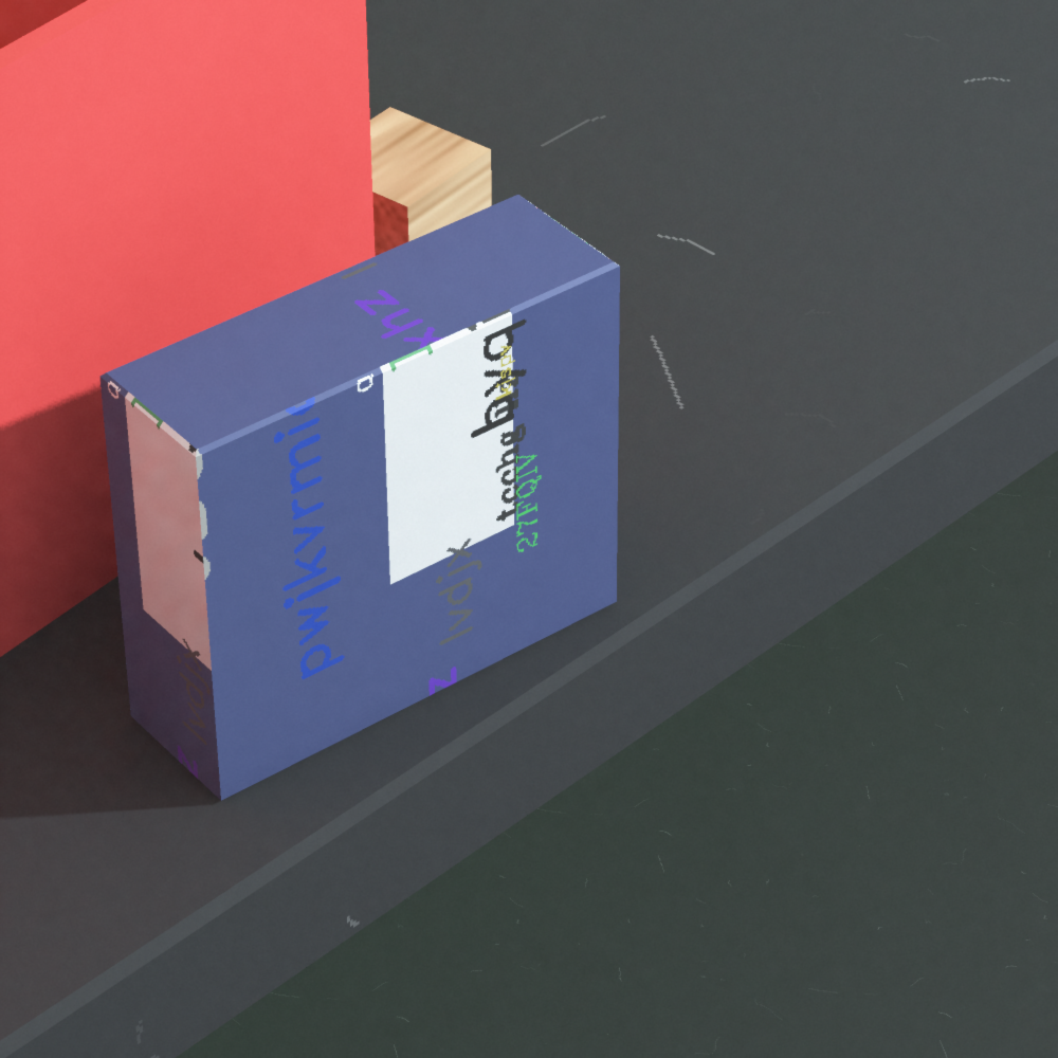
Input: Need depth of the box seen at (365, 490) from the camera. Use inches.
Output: 26.4 in
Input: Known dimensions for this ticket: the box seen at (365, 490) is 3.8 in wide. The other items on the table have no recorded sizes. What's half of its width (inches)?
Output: 1.9 in
